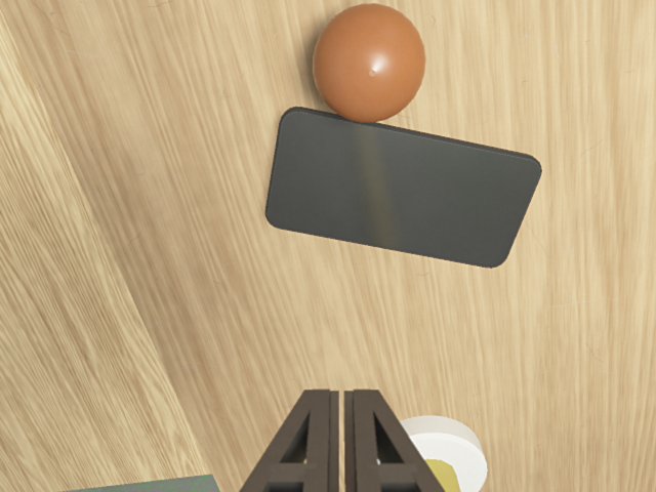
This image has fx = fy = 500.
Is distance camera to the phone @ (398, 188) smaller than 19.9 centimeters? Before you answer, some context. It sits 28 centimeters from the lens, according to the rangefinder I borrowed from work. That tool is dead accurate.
Nope
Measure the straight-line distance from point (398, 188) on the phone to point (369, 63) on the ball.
8.6 centimeters
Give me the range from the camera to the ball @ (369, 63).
20.9 centimeters
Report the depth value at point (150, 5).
24.7 centimeters
